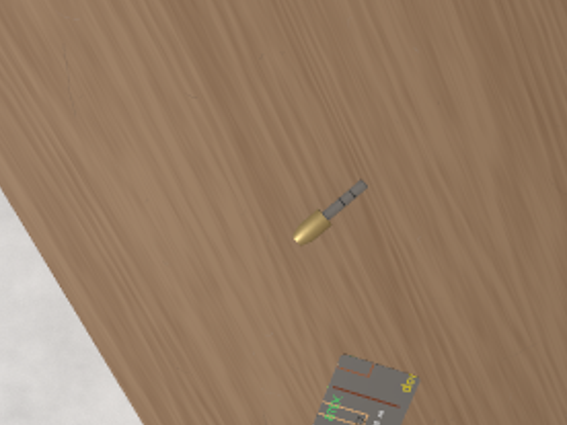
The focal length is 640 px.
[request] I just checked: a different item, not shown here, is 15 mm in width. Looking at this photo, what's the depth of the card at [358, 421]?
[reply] 413 mm
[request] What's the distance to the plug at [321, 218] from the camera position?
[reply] 371 mm
